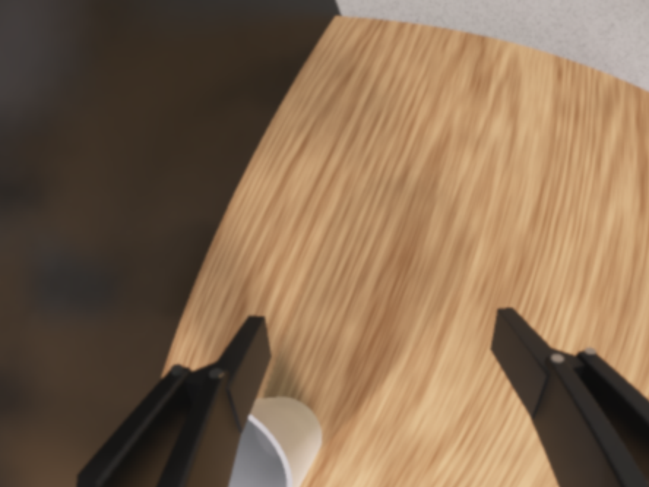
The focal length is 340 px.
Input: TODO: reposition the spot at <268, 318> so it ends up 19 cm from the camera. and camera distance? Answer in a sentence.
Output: I'd estimate 26.5 cm.
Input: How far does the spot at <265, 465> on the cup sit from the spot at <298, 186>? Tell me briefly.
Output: About 23.2 cm.
